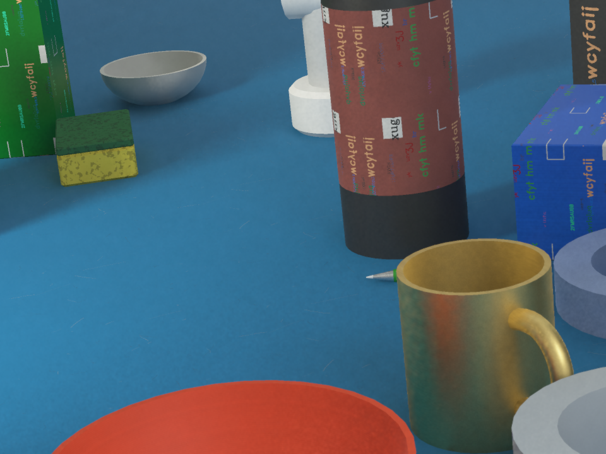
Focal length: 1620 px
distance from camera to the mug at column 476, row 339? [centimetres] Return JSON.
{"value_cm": 70.2}
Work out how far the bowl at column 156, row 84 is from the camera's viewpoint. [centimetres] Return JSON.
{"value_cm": 133.1}
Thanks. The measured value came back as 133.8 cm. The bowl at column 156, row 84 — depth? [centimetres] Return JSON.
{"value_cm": 133.8}
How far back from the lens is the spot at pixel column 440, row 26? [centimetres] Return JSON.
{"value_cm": 93}
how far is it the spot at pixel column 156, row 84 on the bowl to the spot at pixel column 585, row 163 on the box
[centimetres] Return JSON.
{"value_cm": 51.9}
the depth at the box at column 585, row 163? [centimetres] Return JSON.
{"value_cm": 90.8}
